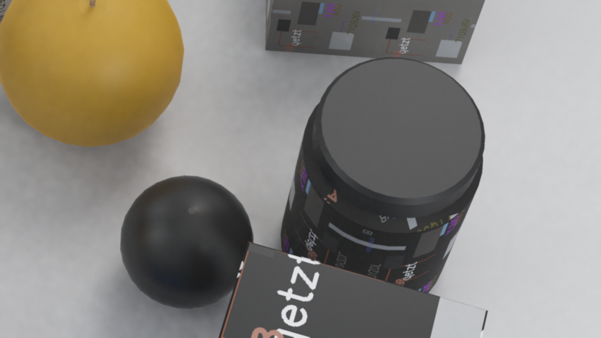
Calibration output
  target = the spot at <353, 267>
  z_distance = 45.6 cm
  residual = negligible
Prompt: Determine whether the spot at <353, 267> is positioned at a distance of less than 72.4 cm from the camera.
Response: yes

